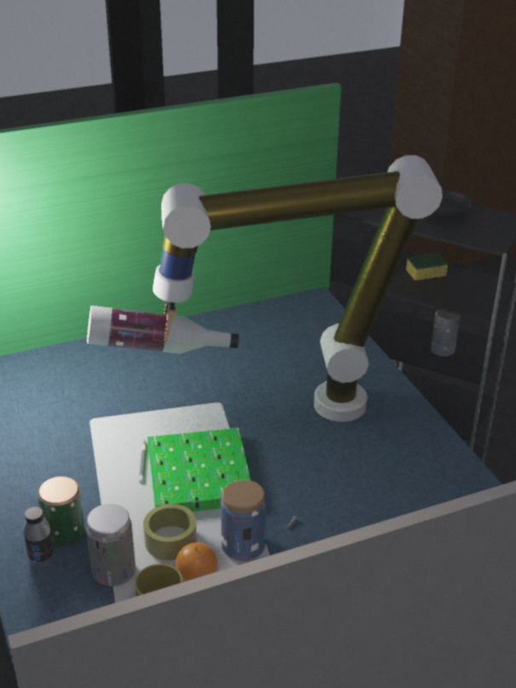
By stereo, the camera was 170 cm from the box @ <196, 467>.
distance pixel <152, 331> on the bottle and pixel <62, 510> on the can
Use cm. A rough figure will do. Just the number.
35
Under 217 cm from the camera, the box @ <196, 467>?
Yes.
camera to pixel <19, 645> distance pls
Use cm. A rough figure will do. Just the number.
98
